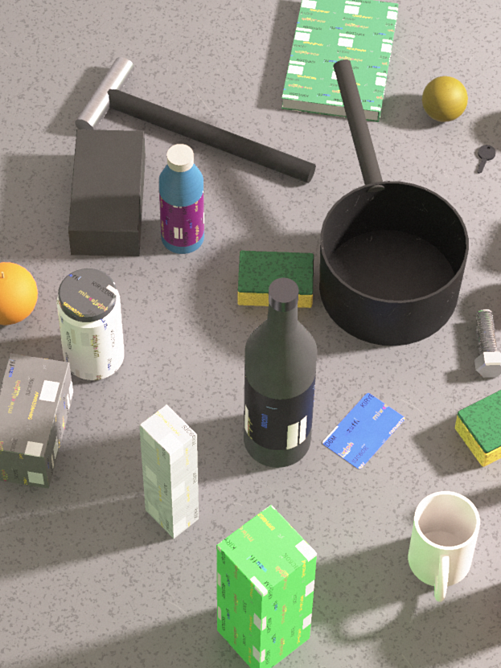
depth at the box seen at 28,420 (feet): 7
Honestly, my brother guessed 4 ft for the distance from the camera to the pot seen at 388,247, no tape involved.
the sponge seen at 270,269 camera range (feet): 8
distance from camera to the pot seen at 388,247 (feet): 8
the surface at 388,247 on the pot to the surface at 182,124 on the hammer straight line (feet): 1
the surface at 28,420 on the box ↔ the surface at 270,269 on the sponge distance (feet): 1
